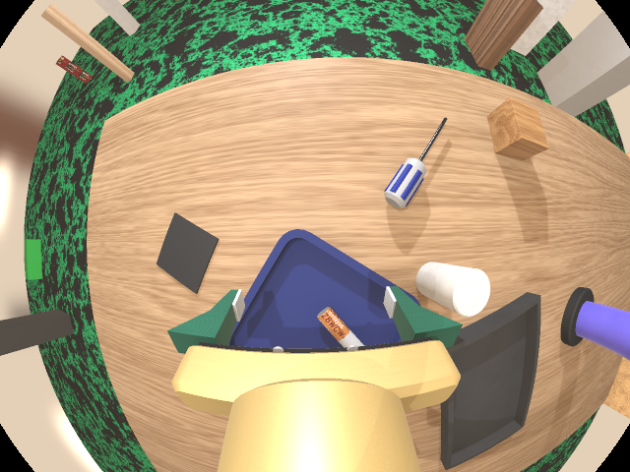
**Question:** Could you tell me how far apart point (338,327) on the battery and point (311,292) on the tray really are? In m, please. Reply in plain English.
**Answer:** approx 0.038 m

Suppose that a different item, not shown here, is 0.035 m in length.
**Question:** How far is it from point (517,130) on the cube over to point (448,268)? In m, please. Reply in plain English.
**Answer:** My estimate is 0.161 m.

